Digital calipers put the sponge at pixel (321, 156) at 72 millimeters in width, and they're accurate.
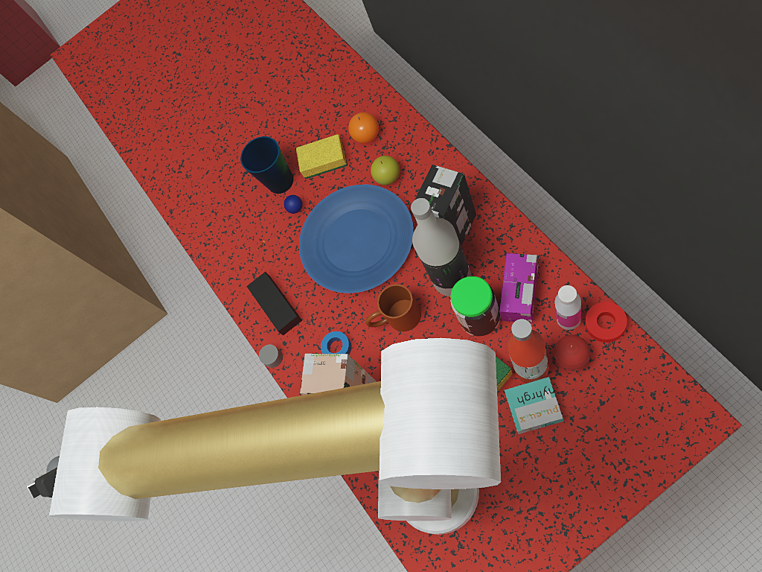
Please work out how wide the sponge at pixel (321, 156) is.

Measured across, the sponge at pixel (321, 156) comes to 72 millimeters.

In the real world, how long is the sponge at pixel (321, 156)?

The true length of the sponge at pixel (321, 156), not its pixel size, is 102 millimeters.

